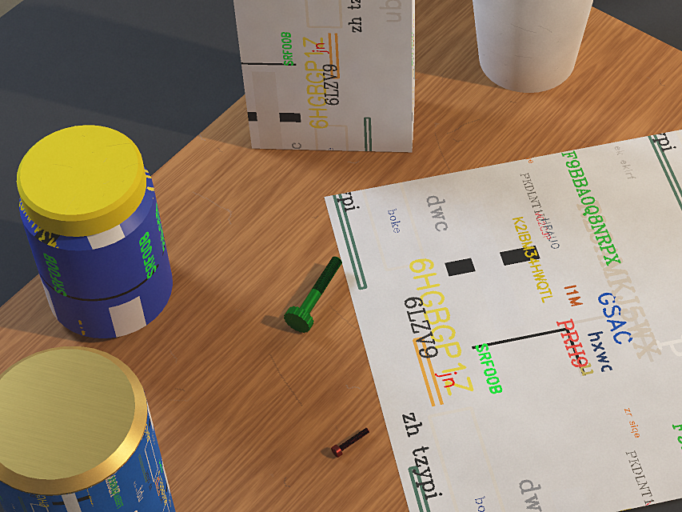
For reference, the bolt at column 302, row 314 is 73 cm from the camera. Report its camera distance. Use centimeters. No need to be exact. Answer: 73
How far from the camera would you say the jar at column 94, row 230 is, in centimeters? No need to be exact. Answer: 67
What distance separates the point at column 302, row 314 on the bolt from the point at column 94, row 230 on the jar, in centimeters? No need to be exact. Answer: 11
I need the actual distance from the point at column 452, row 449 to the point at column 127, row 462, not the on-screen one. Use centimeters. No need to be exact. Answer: 19
